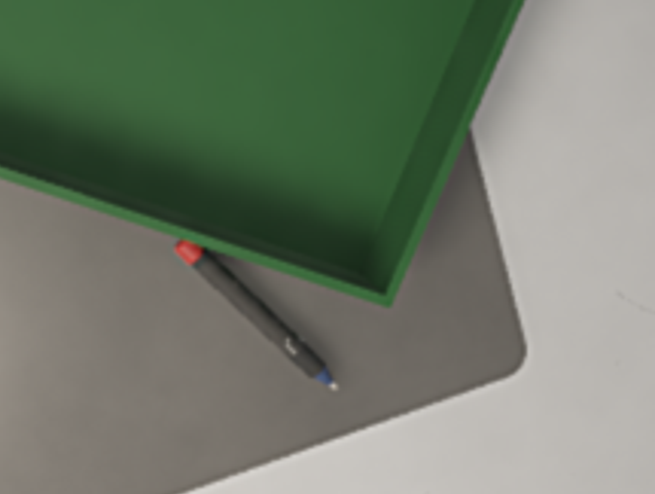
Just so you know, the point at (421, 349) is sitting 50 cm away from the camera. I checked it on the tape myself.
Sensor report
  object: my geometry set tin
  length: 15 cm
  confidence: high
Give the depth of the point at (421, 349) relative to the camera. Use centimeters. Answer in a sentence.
The depth is 50 cm.
